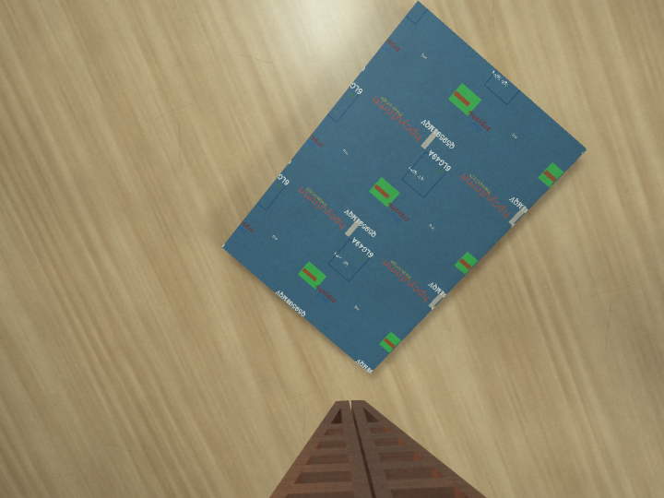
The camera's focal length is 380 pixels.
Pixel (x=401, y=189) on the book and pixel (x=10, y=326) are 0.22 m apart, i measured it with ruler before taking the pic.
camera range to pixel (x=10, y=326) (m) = 0.21
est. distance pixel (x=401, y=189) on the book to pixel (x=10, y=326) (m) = 0.22
